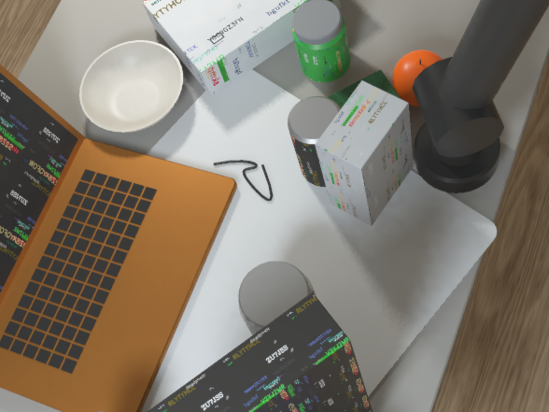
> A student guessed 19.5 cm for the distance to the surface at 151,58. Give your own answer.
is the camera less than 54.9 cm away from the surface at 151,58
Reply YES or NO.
NO
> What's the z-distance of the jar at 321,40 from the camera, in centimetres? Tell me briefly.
Estimated at 117.5 cm.
